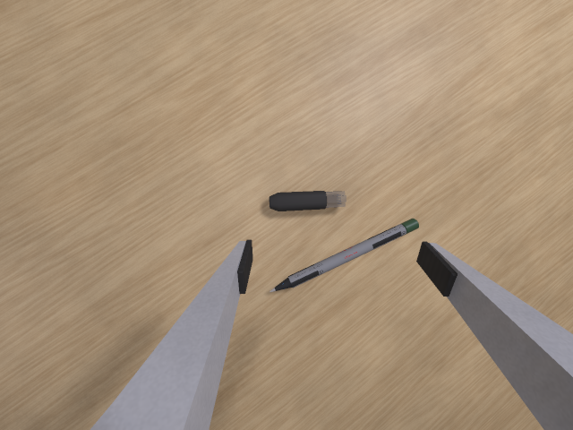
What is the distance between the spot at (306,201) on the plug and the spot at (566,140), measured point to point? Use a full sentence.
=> The straight-line distance between the spot at (306,201) on the plug and the spot at (566,140) is 25.4 centimeters.
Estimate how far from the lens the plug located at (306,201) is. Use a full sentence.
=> The camera is separated from the plug located at (306,201) by 17.3 centimeters.
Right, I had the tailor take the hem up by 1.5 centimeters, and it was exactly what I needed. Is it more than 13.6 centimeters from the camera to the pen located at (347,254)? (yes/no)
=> Yes.
